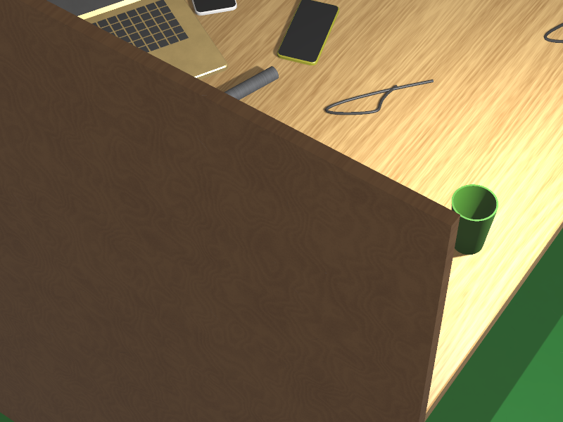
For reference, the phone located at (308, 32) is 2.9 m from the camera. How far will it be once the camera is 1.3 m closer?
1.6 m
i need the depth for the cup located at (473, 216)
About 2.55 m
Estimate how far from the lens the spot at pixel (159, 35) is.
About 2.88 m
